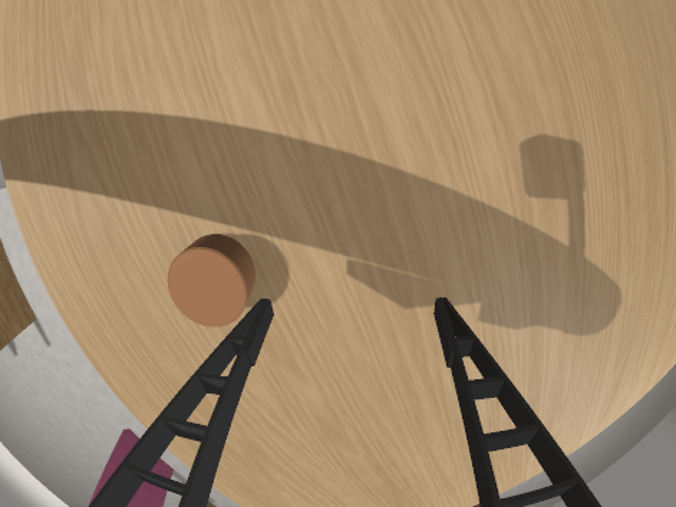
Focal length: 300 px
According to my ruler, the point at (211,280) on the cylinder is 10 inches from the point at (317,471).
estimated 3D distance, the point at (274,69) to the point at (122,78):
4 inches
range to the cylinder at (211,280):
6 inches
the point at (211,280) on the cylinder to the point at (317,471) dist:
10 inches
